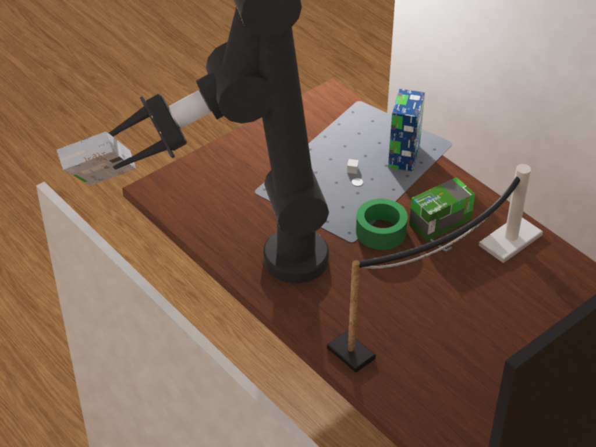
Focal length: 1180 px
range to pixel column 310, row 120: 2.81 m
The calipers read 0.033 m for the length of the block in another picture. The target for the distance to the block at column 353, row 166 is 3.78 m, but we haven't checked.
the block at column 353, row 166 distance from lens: 2.66 m
